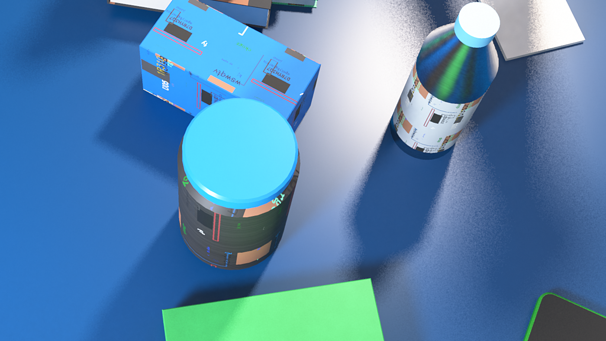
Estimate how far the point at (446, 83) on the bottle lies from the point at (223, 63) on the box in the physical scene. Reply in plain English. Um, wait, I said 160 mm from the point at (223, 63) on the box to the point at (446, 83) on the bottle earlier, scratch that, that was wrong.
Straight-line distance, the point at (223, 63) on the box to the point at (446, 83) on the bottle: 179 mm.
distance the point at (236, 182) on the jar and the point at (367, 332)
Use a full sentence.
As the crow flies, the point at (236, 182) on the jar to the point at (367, 332) is 174 mm.
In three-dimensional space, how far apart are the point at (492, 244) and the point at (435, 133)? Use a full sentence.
As the crow flies, the point at (492, 244) to the point at (435, 133) is 109 mm.
